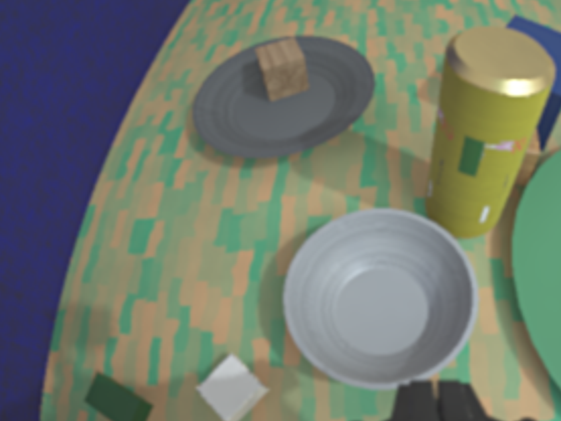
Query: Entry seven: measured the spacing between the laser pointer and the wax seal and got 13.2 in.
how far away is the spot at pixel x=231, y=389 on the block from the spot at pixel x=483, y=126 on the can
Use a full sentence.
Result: The direct distance between the spot at pixel x=483, y=126 on the can and the spot at pixel x=231, y=389 on the block works out to 7.6 in.
